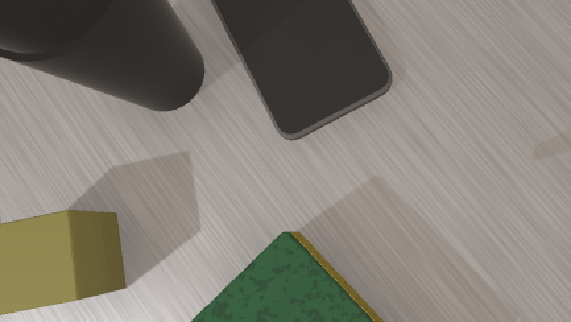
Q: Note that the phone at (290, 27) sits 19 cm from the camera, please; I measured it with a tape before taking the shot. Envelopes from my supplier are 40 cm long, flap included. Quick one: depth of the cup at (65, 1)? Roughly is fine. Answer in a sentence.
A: The cup at (65, 1) has a depth from the camera of 17 cm.
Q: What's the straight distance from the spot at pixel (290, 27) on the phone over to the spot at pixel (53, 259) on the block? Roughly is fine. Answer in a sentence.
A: From the spot at pixel (290, 27) on the phone to the spot at pixel (53, 259) on the block it is 13 cm.
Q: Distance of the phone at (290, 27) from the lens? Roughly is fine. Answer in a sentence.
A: The phone at (290, 27) sits 19 cm from the camera.
